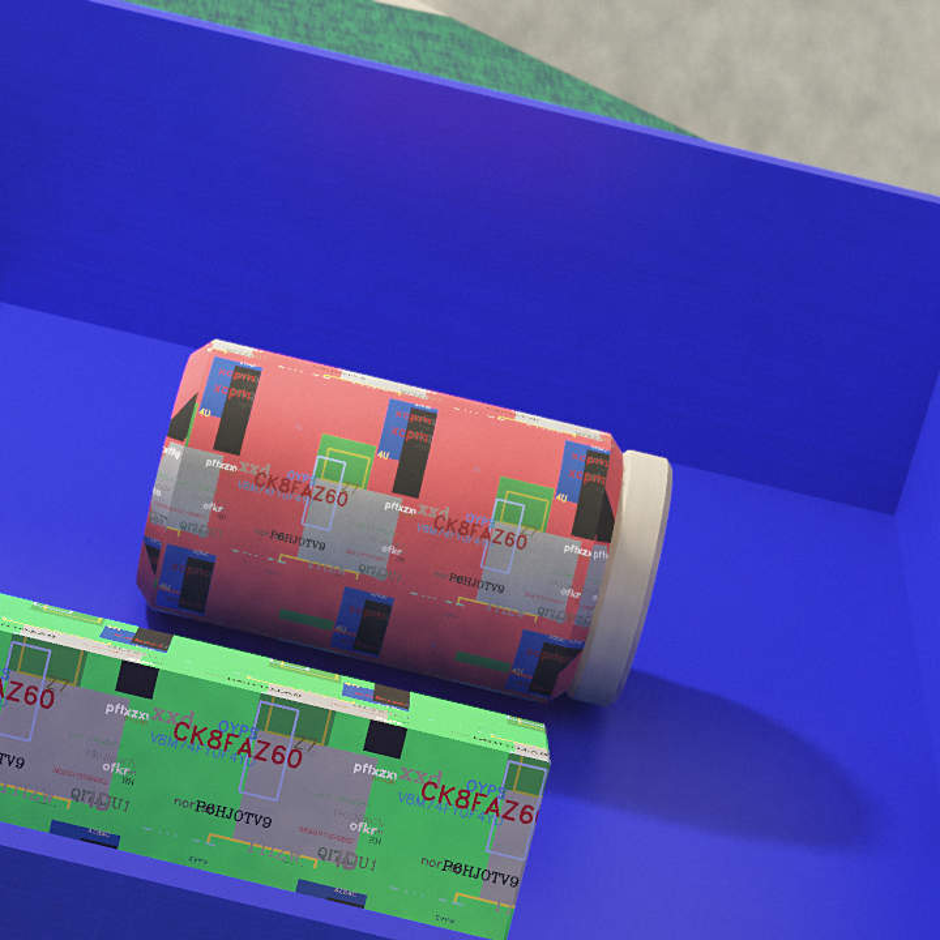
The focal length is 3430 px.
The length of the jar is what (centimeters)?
14.6
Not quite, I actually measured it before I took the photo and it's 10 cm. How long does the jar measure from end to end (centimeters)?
10
